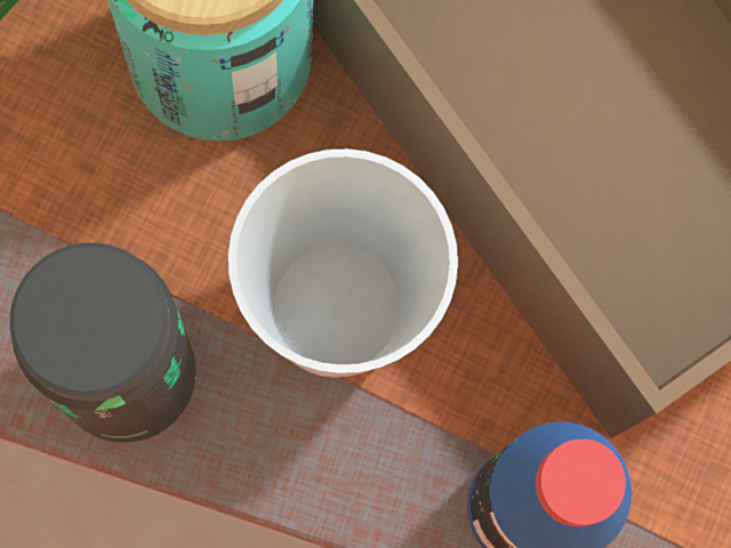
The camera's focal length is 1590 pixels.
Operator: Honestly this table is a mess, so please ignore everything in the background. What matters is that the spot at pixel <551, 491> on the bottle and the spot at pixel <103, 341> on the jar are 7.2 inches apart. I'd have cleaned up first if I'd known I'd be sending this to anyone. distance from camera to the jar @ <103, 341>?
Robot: 24.3 inches.
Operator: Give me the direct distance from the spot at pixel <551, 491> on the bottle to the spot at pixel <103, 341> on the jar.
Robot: 7.2 inches.
